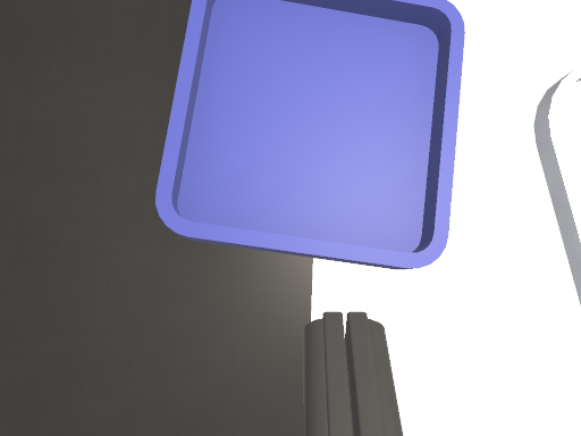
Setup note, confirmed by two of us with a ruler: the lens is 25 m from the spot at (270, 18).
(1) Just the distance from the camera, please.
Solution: I think there's been a mix-up: it looks like 24.6 cm, not 25 m.
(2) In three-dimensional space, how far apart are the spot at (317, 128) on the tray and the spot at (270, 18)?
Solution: 6.8 cm.
